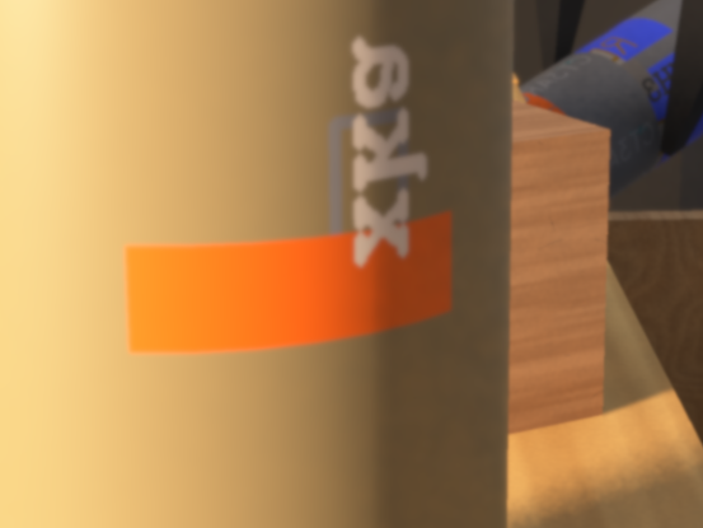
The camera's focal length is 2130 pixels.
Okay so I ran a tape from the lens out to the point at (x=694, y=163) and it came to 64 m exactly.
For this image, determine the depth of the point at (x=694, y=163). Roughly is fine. Roughly 64 inches. The 64 m figure must have the wrong number or unit.
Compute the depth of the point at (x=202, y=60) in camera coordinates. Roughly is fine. ~6 inches
